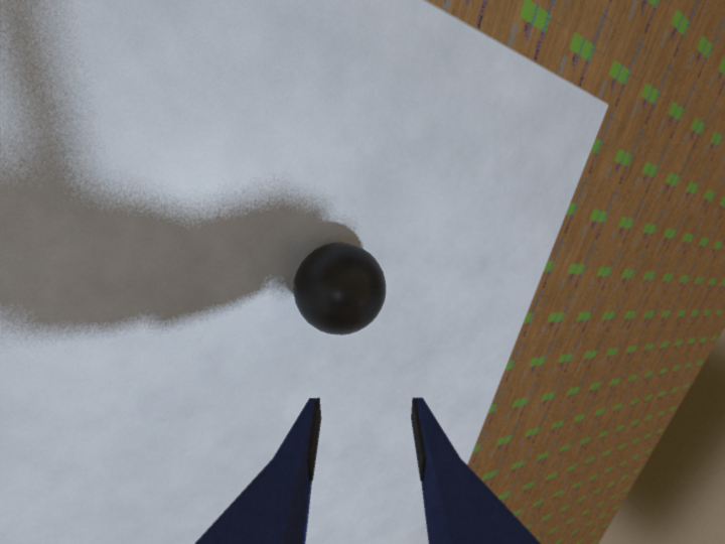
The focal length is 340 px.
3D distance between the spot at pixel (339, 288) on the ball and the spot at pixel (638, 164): 203.3 centimetres
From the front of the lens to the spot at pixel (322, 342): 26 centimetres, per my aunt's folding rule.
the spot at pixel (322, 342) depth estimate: 26 centimetres
